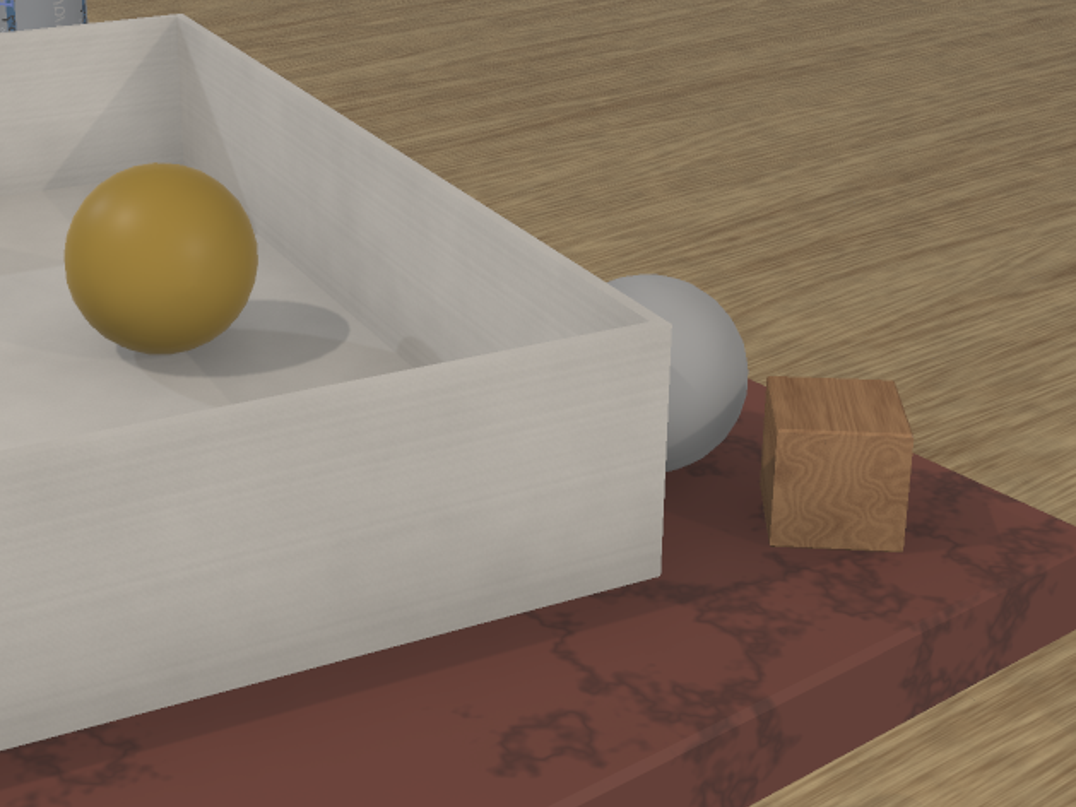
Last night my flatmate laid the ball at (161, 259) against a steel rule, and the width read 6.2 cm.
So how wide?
6.2 cm.
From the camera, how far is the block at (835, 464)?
Roughly 48.5 cm.
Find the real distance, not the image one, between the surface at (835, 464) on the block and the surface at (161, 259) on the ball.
Roughly 21.8 cm.
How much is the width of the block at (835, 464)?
Roughly 3.9 cm.
